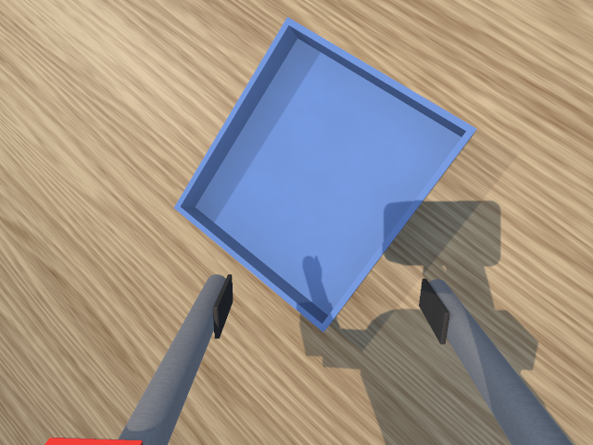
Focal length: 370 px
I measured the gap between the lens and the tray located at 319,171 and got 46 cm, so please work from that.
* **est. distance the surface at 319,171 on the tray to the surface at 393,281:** 16 cm
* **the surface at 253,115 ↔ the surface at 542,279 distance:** 38.6 cm
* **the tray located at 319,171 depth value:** 46 cm
